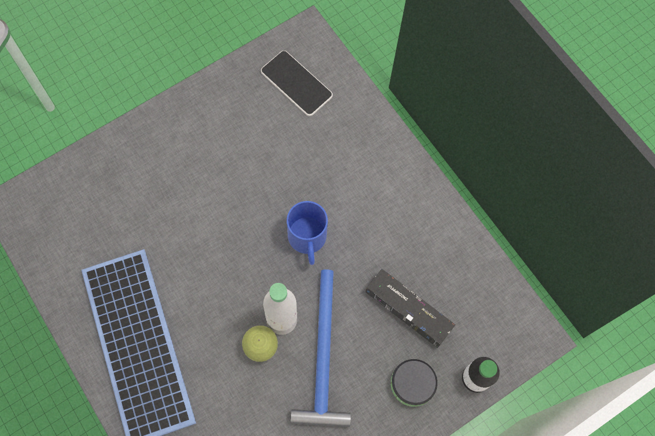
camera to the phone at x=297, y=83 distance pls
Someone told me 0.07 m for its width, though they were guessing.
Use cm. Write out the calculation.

True size ~ 7.4 cm
Endpoints: (285, 95), (307, 71)
Apparent size = sqrt((307 - 285)**2 + (95 - 71)**2) = 33 px
Focal length ~ 860 px
Distance = focal length * true size / apparent size = 860 * 7.4 / 33 = 192.8 cm
